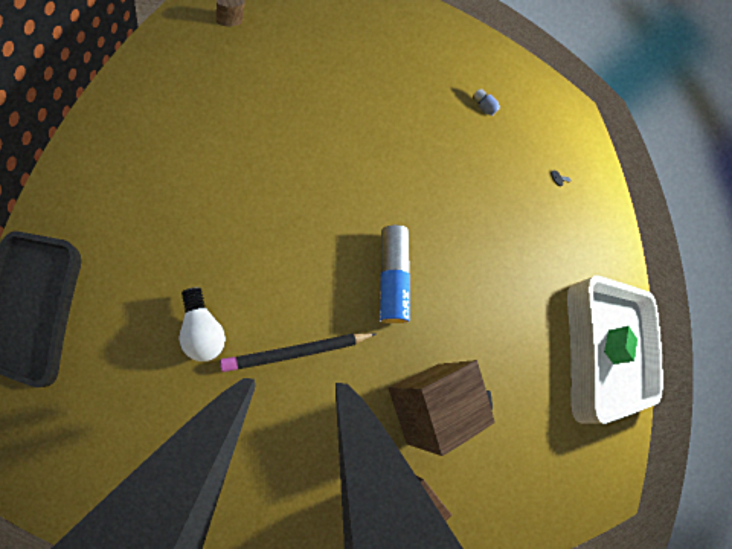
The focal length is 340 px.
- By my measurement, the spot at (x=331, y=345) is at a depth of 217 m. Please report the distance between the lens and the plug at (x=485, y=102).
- The plug at (x=485, y=102) sits about 361 millimetres away.
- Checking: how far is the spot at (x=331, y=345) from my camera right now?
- About 217 millimetres, going by the photo. Is 217 m a typo?
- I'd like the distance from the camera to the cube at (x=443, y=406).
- Roughly 193 millimetres.
